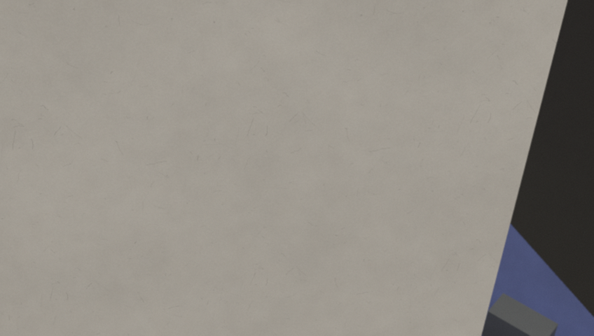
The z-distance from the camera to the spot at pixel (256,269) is 14.2 in.
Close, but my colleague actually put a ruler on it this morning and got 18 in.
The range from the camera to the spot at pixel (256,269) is 18 in.
